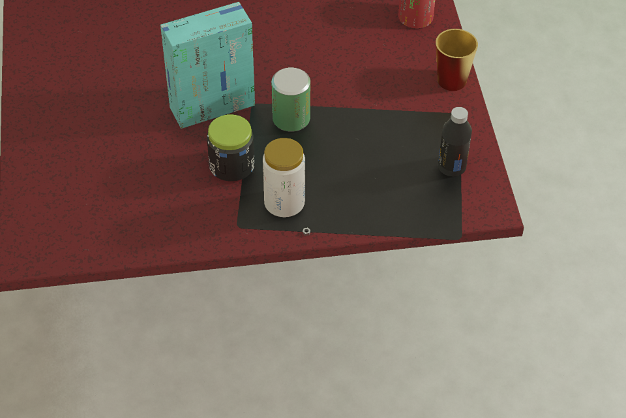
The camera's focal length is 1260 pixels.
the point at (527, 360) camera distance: 10.2 feet
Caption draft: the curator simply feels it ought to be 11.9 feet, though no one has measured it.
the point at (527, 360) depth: 10.2 feet
